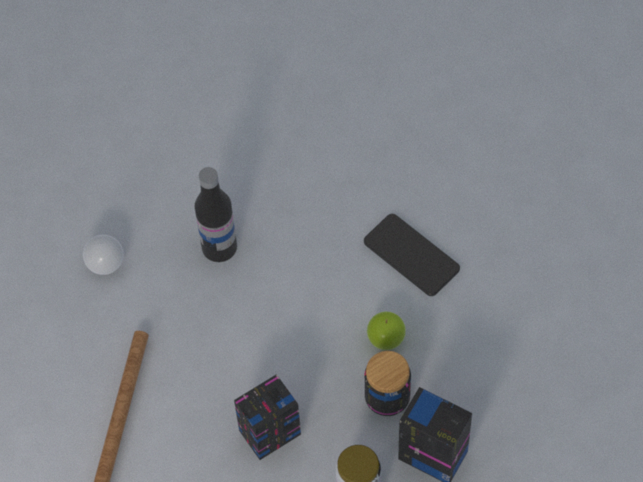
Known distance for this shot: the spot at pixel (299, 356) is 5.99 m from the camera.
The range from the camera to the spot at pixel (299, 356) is 5.99 m.
